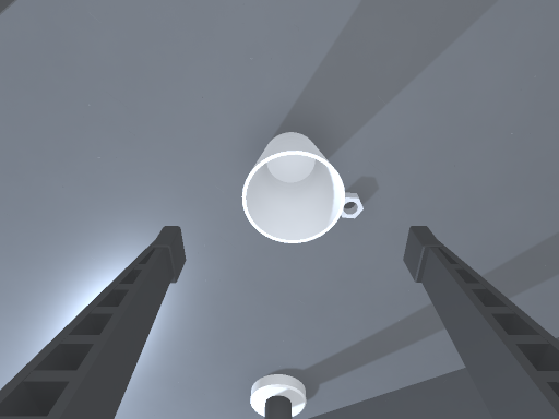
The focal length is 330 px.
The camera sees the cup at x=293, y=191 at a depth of 13.9 inches.
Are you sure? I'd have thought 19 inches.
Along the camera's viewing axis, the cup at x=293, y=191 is 13.9 inches out.
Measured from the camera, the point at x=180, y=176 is 14.6 inches away.
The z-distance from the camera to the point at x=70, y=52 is 12.3 inches.
